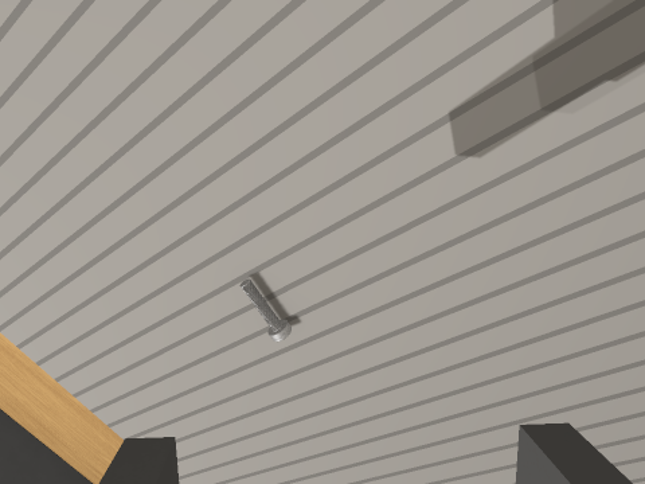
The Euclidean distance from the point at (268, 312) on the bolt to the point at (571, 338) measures 14cm.
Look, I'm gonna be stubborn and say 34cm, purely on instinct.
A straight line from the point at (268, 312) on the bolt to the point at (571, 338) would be 14cm long.
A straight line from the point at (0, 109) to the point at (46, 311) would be 12cm long.
